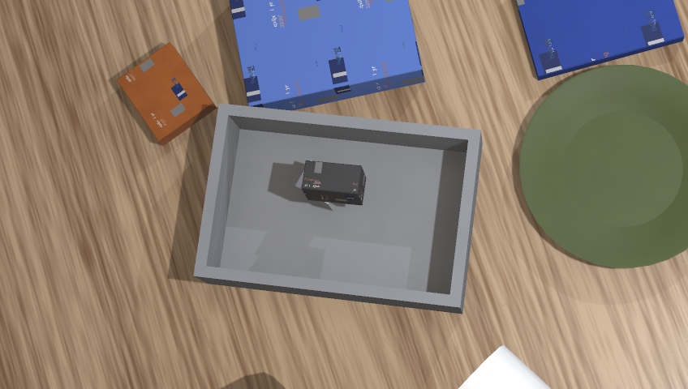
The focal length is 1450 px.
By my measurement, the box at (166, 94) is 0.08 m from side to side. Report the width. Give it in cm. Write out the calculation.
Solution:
True span = 8.0 cm (from the question)
So the width is 8.0 cm.
